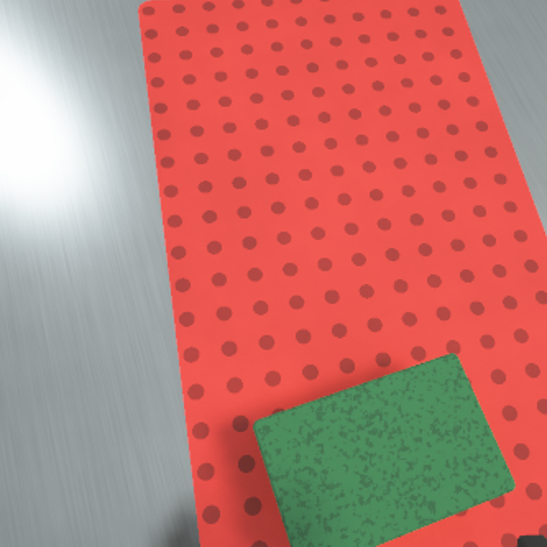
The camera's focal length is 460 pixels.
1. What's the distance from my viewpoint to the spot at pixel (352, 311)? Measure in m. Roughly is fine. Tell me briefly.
About 0.23 m.
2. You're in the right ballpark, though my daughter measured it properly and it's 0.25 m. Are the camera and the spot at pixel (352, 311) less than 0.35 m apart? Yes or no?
yes
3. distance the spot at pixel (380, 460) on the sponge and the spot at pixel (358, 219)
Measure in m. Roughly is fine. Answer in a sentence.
It comes to 0.14 m.
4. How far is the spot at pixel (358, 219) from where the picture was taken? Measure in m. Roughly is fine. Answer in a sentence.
It's 0.27 m away.
